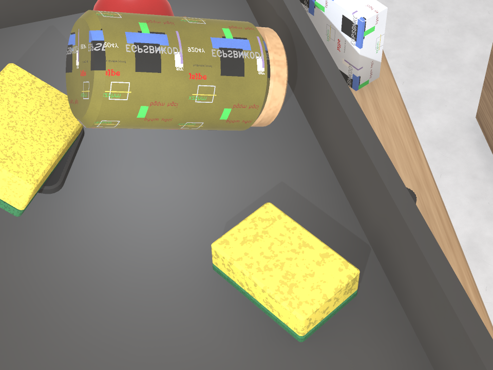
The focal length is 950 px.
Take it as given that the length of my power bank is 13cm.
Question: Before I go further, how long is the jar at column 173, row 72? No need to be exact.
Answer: 16cm

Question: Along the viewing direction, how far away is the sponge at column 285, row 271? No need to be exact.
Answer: 62cm

